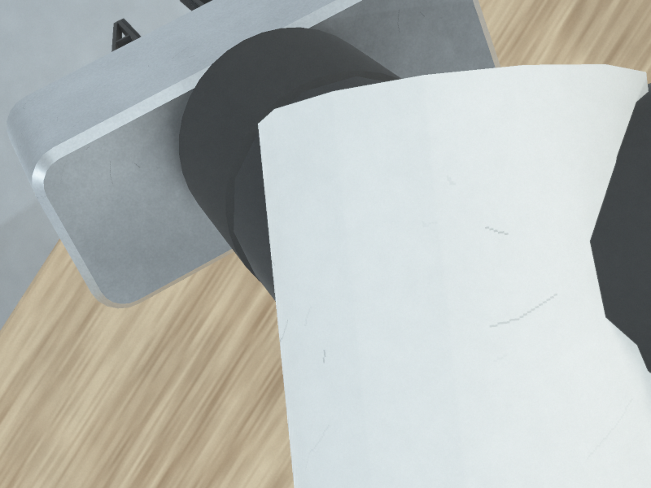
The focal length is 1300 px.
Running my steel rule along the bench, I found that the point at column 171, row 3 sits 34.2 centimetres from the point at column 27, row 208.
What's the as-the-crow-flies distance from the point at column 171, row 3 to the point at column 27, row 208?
34.2 centimetres.
